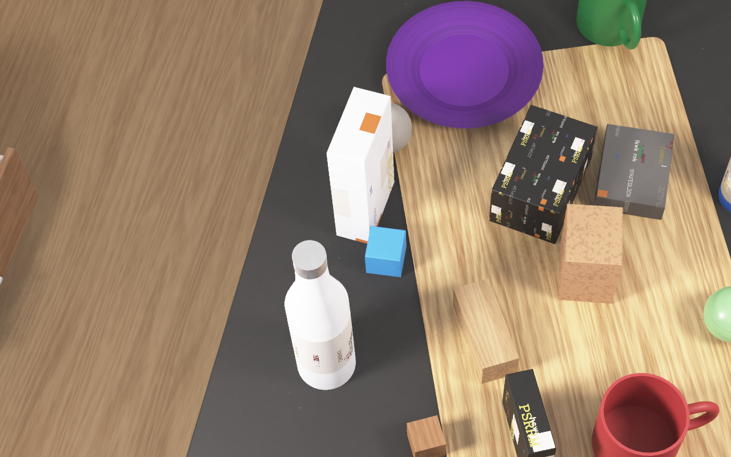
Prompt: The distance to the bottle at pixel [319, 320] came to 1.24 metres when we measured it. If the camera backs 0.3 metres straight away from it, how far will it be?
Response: 1.54 metres

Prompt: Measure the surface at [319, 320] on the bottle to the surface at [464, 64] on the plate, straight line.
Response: 0.44 metres

